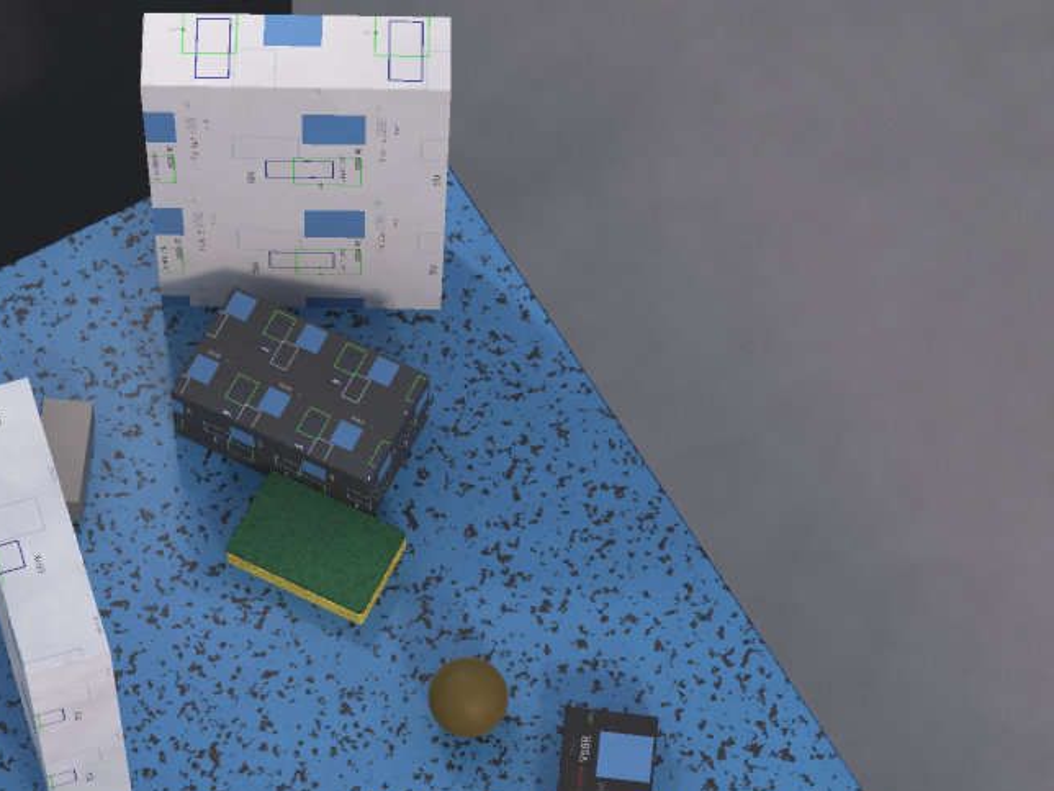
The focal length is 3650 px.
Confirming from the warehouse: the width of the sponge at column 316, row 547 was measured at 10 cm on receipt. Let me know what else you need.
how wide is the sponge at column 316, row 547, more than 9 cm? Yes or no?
Yes
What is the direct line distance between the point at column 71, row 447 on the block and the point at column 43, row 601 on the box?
45 cm
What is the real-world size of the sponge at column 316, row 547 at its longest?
15 cm
